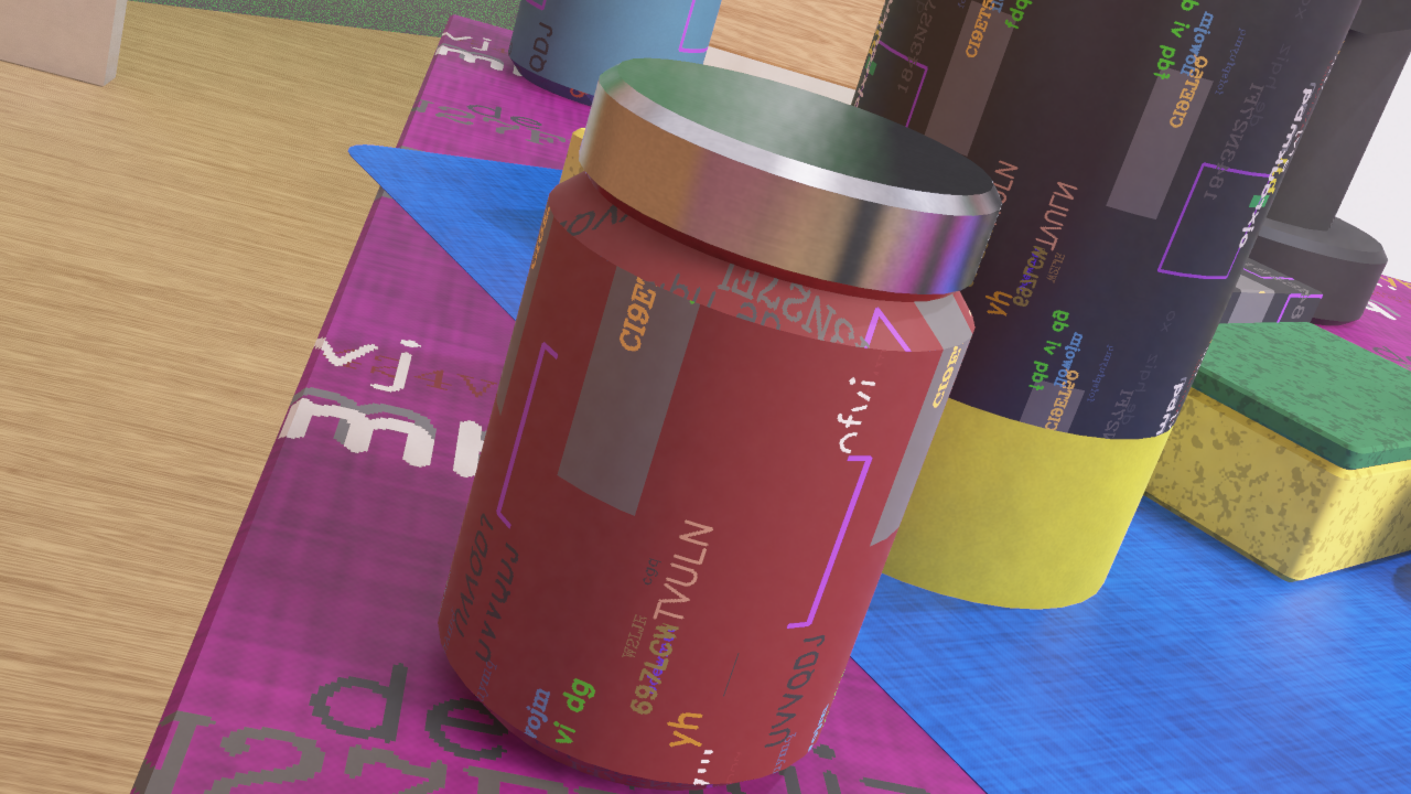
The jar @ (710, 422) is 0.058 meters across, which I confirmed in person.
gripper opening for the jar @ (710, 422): 0.058 meters.
